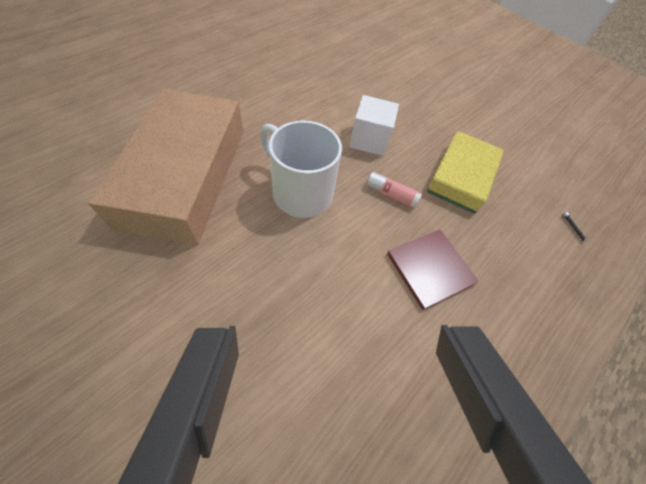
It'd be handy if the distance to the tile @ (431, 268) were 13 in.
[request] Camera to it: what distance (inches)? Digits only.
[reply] 14.6
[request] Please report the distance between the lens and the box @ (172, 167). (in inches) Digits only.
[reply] 14.1
